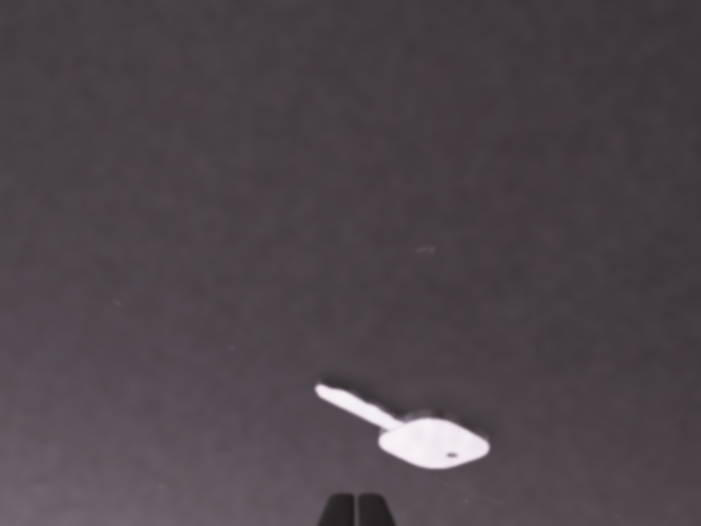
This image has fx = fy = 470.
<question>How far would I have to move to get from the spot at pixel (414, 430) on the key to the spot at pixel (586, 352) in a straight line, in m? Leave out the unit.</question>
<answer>0.05</answer>
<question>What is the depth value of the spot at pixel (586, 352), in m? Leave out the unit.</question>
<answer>0.1</answer>
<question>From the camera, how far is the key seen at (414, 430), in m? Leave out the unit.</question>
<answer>0.13</answer>
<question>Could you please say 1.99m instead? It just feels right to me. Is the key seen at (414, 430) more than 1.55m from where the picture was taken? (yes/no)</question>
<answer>no</answer>
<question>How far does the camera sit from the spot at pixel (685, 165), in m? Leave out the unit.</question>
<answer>0.07</answer>
